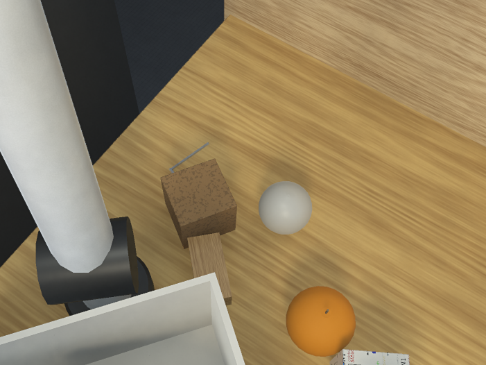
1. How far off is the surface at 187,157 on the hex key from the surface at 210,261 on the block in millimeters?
166 millimeters.
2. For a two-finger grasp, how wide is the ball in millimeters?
64 millimeters.
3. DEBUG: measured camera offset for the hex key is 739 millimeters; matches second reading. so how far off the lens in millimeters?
739 millimeters.
